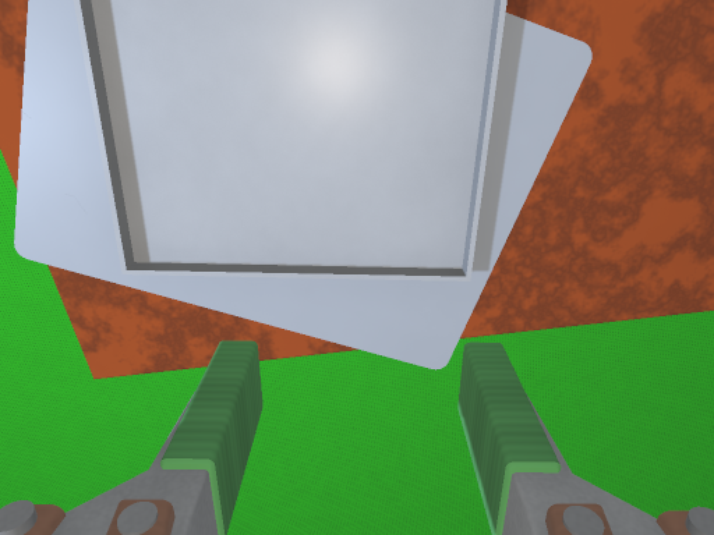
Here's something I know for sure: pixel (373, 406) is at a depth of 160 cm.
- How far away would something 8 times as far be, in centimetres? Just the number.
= 1280
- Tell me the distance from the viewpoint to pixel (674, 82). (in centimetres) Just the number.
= 33
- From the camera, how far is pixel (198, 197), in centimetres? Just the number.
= 35.4
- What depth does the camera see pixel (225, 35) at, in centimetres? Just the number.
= 31.3
